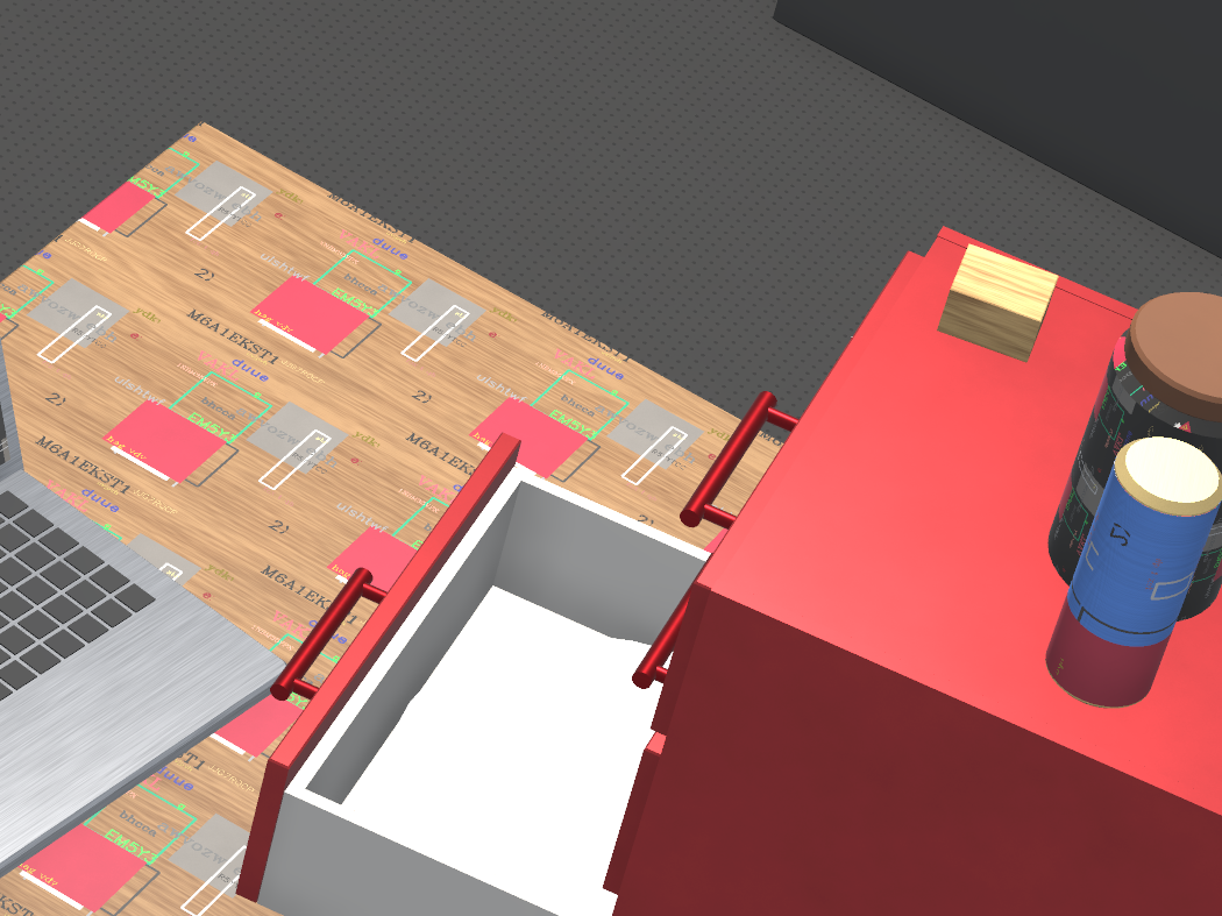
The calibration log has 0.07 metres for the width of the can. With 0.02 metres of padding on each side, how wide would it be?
Going by the figure you gave, it's 0.11 metres.
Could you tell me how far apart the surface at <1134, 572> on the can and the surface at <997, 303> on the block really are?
I get 0.37 metres.
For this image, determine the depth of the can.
Depth: 3.6 metres.
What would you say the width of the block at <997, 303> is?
0.07 metres
